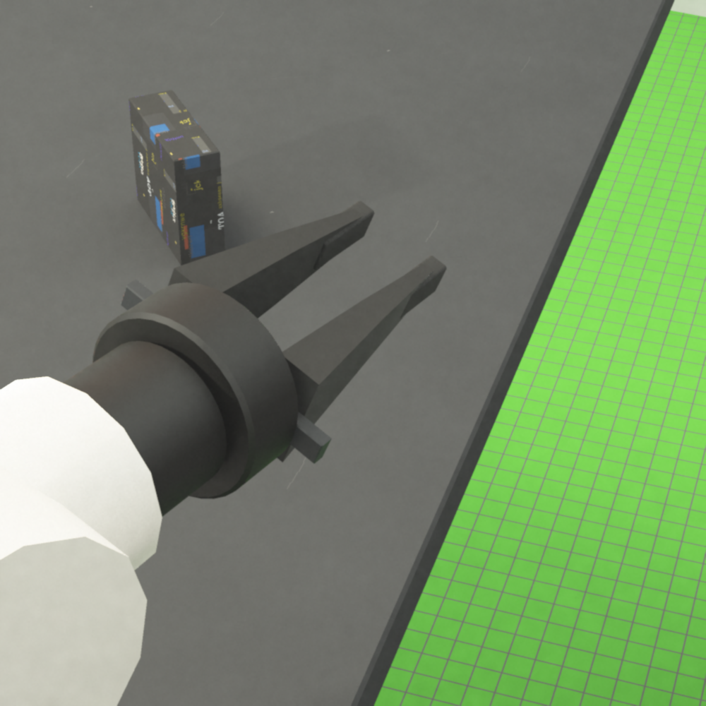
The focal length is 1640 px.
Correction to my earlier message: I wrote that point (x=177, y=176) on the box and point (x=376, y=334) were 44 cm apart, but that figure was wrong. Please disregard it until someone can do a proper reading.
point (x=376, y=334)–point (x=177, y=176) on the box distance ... 36.5 cm
